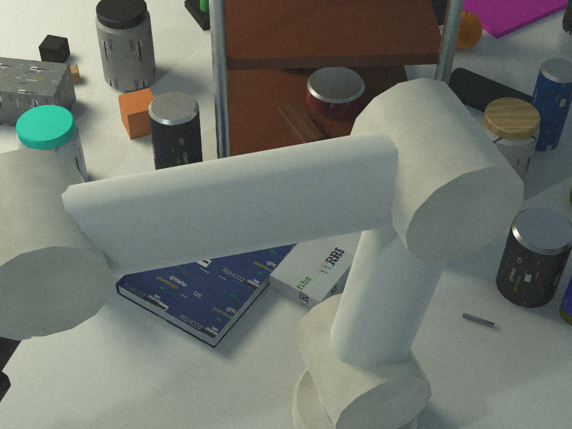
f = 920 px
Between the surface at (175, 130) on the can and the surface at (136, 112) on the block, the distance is 14 centimeters.
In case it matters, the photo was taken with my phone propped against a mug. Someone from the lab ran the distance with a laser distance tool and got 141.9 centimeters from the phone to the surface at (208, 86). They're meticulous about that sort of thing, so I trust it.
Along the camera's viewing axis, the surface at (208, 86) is 141.9 centimeters out.
